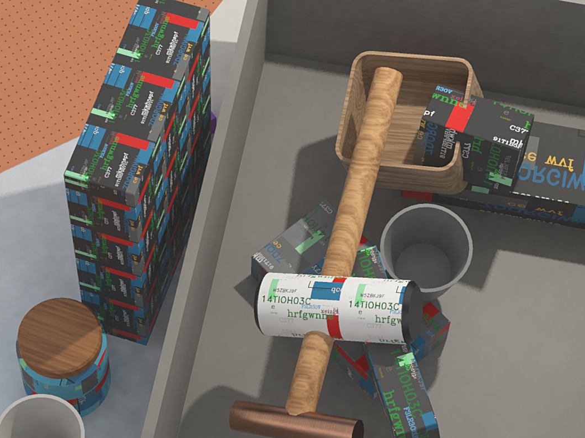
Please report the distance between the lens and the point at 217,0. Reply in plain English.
The point at 217,0 sits about 271 cm away.
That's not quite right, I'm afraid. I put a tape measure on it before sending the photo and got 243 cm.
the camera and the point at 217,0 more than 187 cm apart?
yep
